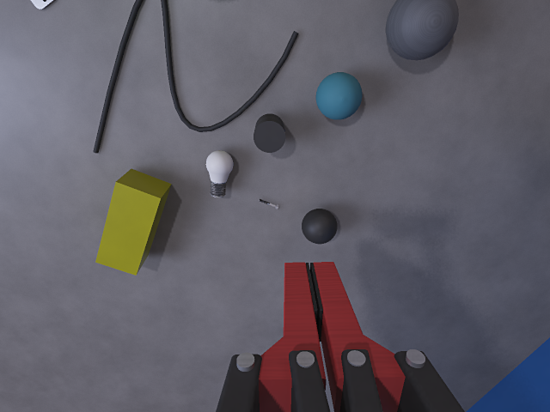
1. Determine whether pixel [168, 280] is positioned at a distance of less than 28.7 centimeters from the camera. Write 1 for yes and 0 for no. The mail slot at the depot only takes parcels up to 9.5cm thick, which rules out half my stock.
0.
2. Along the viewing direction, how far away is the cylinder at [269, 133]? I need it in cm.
31.4
